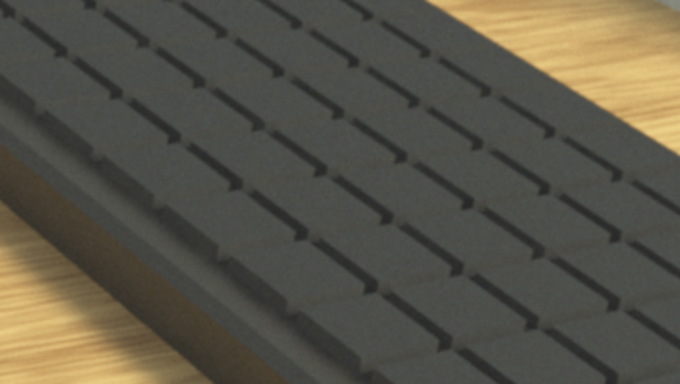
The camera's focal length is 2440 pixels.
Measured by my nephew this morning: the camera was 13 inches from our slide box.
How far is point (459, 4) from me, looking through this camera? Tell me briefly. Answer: Along the camera's viewing axis, point (459, 4) is 22.6 inches out.
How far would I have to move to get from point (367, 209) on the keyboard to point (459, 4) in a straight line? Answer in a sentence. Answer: The direct distance between point (367, 209) on the keyboard and point (459, 4) works out to 6.3 inches.
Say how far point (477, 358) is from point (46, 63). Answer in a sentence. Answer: Measured in 3D, the distance from point (477, 358) to point (46, 63) is 4.5 inches.
